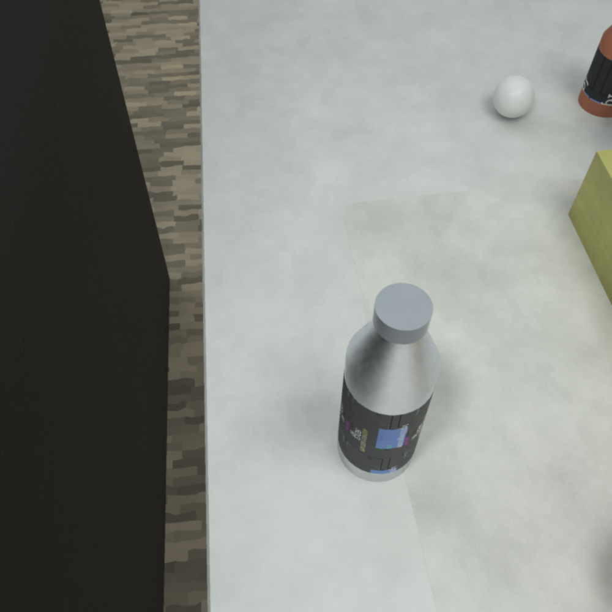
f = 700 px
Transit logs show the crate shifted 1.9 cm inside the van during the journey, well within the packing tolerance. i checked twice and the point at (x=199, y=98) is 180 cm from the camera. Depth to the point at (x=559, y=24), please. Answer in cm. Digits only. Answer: 81.8
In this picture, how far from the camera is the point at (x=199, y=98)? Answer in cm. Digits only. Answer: 180
